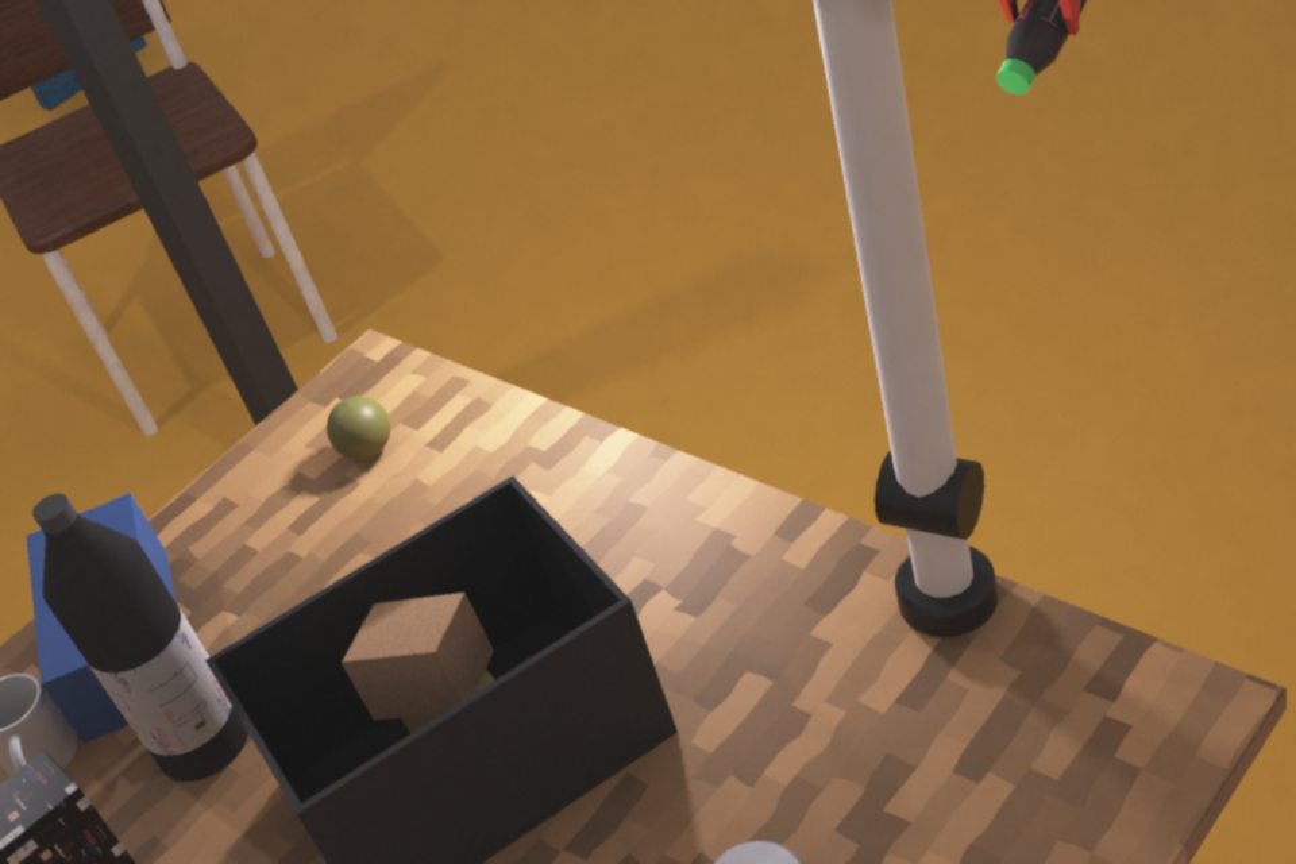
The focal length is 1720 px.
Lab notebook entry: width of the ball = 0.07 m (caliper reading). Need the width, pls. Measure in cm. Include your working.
Physical span ≈ 7.0 cm (from the question)
There's nothing to calculate: the width is 7.0 cm.
